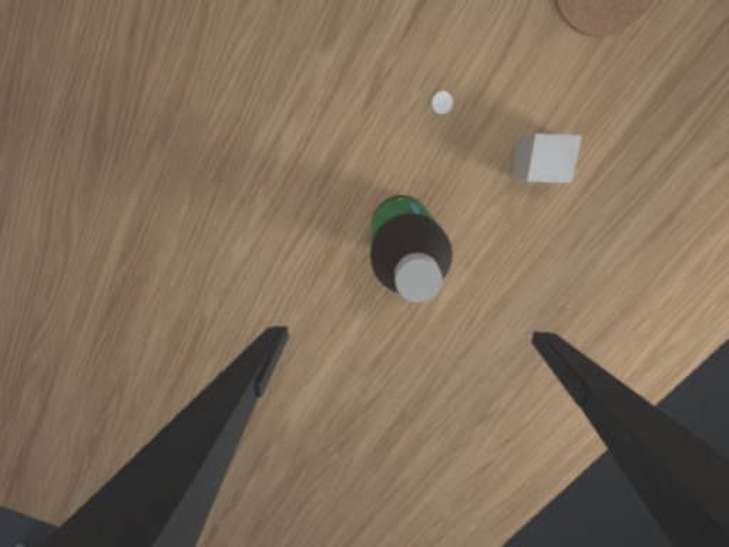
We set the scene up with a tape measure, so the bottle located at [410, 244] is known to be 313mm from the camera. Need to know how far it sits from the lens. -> 313mm
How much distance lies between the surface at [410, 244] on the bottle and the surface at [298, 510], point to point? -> 622mm
